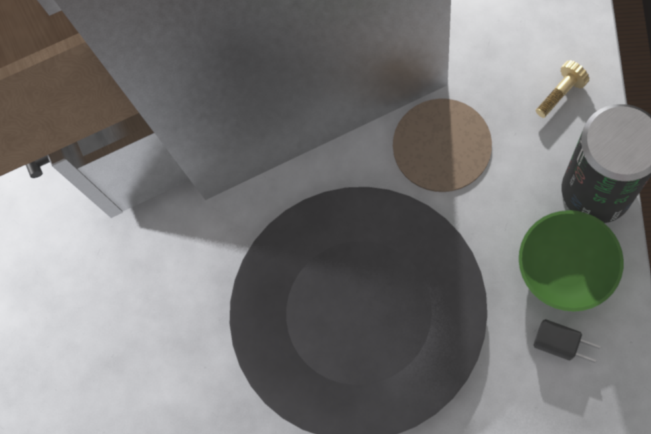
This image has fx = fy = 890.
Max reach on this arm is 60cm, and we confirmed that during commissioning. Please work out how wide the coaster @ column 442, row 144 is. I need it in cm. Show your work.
Distance ≈ 83.5 cm
Opposite edges: (393, 145), (491, 145)
Size in the image = 491 - 393 = 98 px
Actual size = distance * size in the image / focal length = 83.5 * 98 / 890 = 9.2 cm
